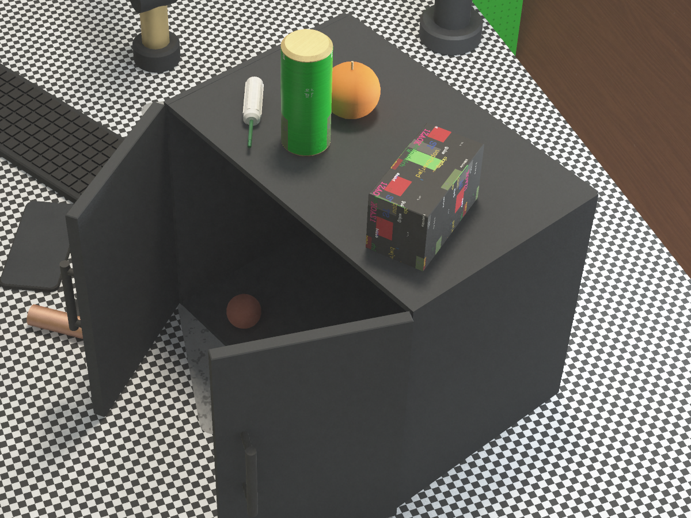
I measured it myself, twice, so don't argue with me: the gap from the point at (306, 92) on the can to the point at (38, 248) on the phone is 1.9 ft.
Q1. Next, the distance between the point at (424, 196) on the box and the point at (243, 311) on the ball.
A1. 1.5 ft

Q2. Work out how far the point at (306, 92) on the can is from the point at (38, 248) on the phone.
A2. 1.9 ft

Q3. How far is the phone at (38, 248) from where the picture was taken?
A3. 6.6 ft

